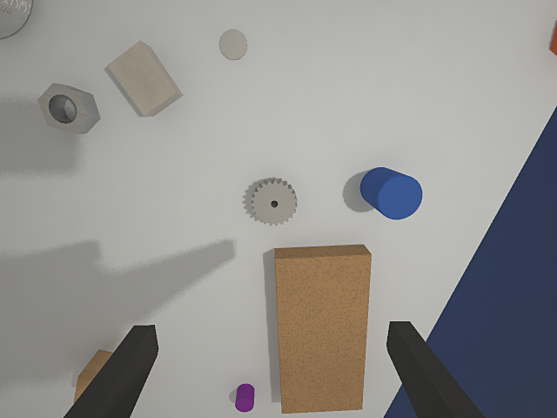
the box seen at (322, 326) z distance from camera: 0.262m
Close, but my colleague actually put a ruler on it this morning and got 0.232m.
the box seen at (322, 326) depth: 0.232m
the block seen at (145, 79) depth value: 0.181m
